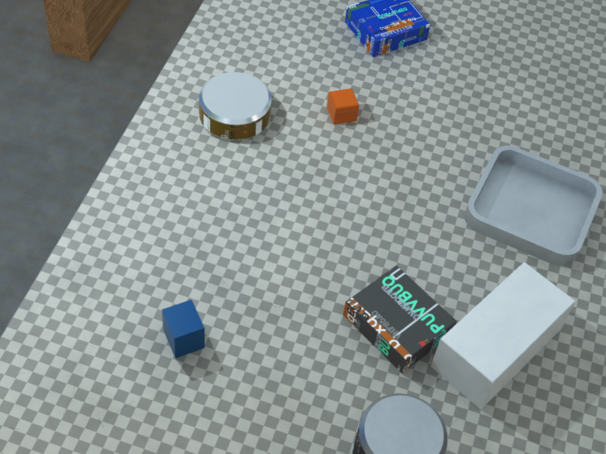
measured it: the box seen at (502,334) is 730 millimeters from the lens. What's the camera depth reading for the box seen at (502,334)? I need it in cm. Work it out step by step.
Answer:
Depth ≈ 73.0 cm (as stated)
No estimate is needed, so the answer is 73.0 cm.
